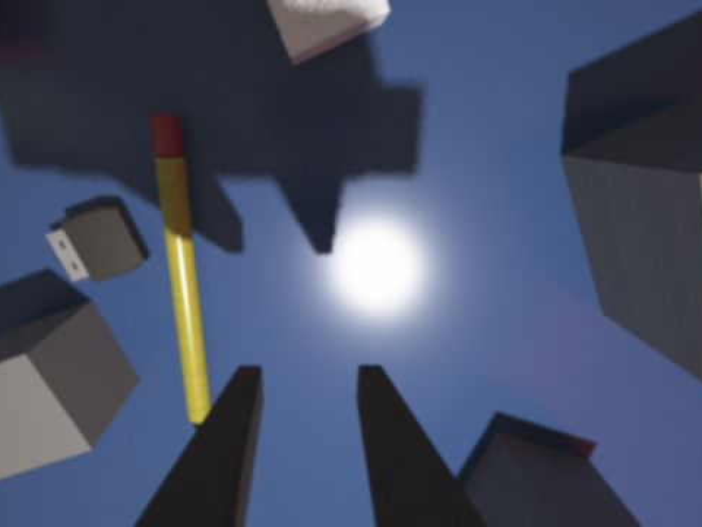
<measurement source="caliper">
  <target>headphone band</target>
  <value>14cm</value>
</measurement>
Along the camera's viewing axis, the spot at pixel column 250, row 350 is 17.2cm out.
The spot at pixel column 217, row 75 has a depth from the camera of 13.6cm.
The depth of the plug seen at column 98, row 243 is 14.4cm.
